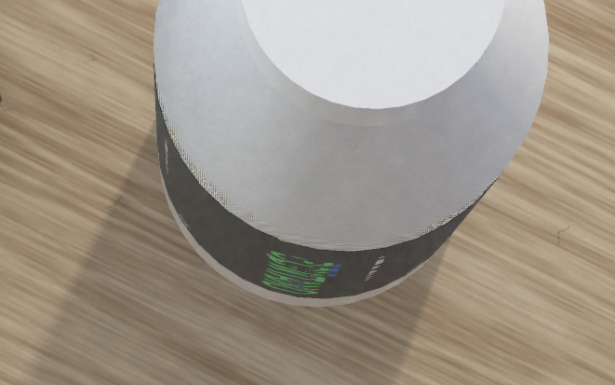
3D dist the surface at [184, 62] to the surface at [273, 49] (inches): 1.4
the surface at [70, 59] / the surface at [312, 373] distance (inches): 2.5
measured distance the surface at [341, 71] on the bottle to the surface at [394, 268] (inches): 3.6
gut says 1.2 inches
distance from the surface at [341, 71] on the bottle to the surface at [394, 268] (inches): 3.6
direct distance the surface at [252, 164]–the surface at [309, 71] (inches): 1.3
